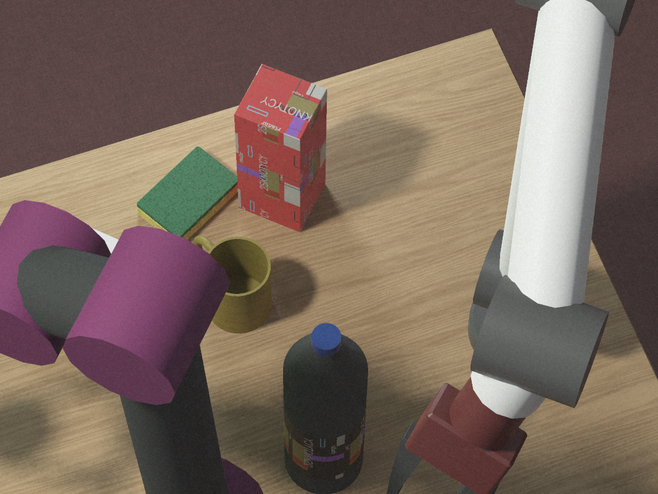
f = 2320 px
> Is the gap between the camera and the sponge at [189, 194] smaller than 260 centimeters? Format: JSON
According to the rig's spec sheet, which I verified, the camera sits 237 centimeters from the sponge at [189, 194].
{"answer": true}
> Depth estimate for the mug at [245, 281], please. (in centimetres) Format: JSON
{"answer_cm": 234}
